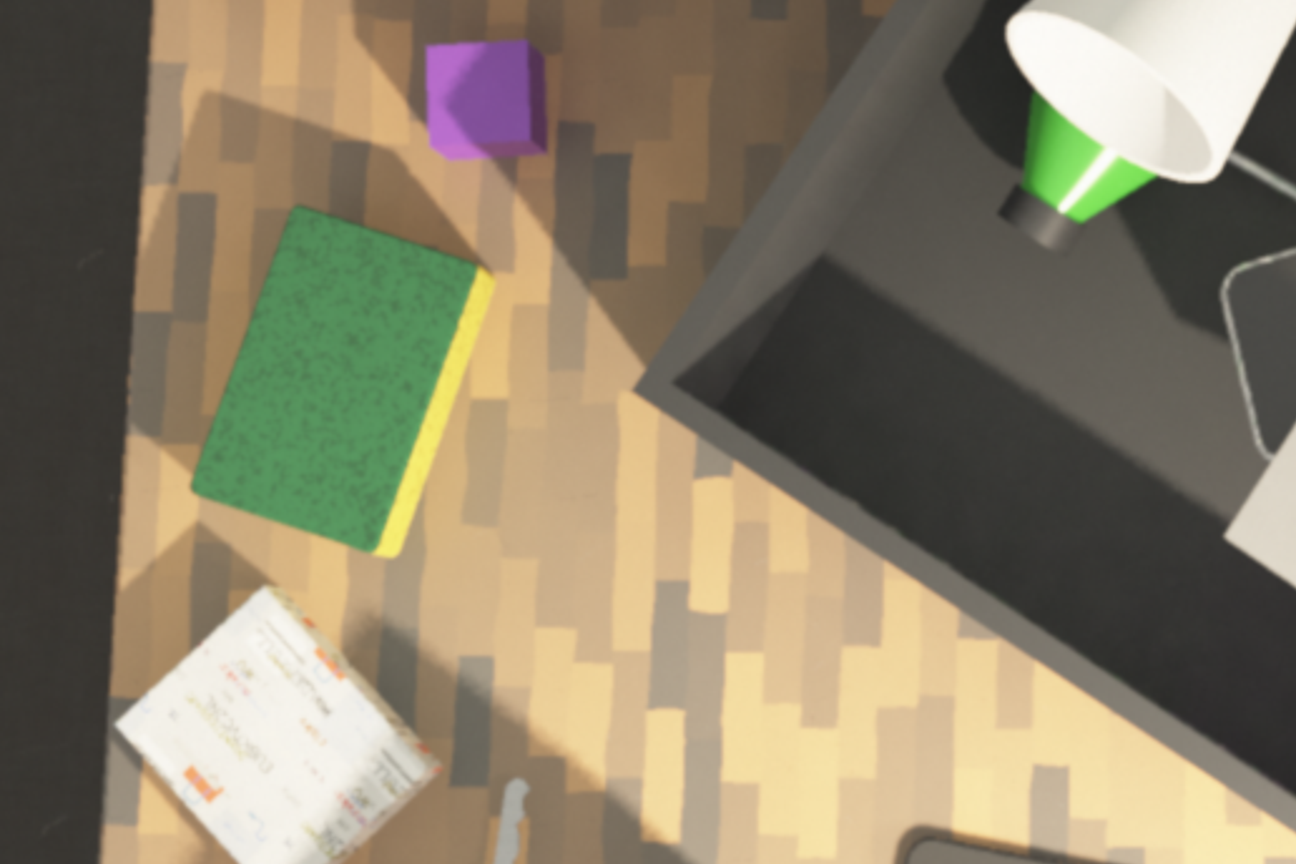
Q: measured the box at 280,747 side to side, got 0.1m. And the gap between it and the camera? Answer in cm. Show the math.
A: Real span ≈ 10.0 cm (given)
Edges: (194, 652), (364, 840)
Span in pixels = √((364 - 194)² + (840 - 652)²) = 253 px
Focal length ≈ 3900 px
Depth = focal length × real span / span in pixels = 3900 × 10.0 / 253 = 154.2 cm
